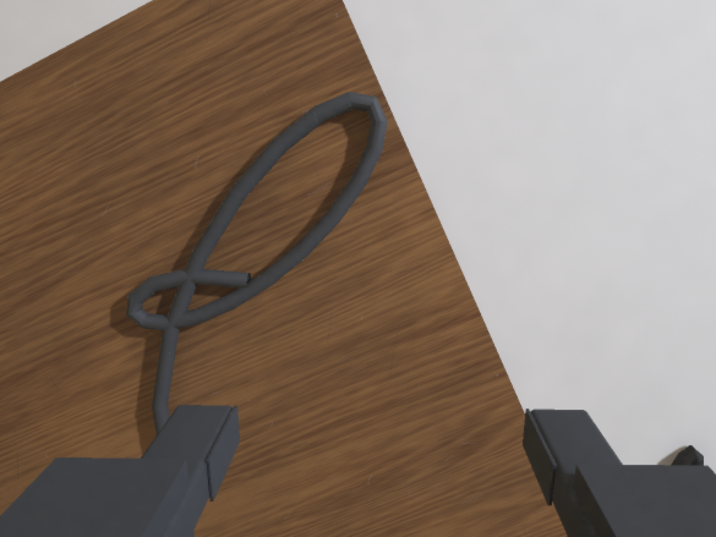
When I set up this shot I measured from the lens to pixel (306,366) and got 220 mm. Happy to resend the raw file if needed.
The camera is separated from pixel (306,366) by 220 mm.
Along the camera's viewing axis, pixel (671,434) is 223 mm out.
